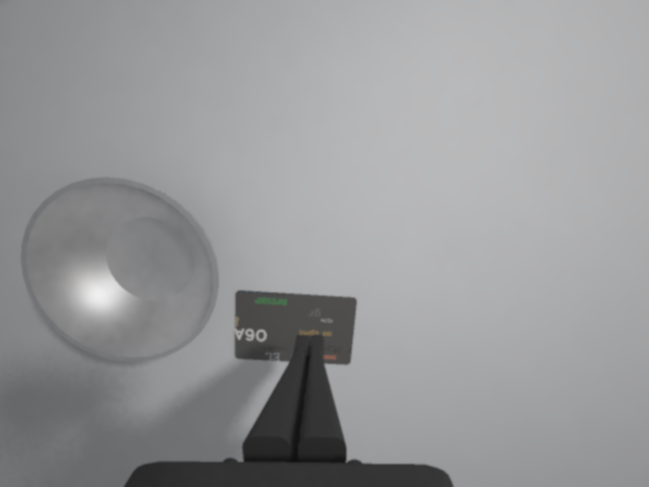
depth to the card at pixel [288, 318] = 9 inches
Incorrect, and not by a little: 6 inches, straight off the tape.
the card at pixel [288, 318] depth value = 6 inches
